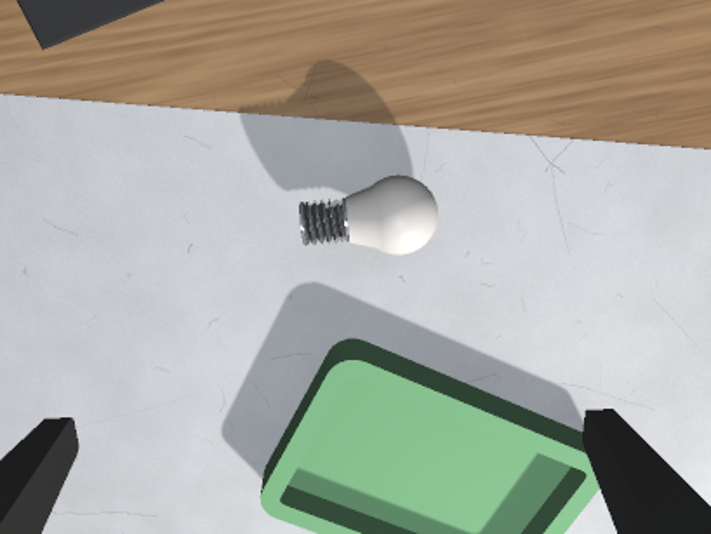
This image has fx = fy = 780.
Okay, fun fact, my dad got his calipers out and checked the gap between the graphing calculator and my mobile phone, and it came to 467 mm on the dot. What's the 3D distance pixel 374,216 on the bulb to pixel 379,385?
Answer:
63 mm.
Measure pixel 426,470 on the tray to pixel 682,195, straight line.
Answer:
130 mm.
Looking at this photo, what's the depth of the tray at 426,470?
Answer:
288 mm.
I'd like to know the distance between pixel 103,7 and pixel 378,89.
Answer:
90 mm.
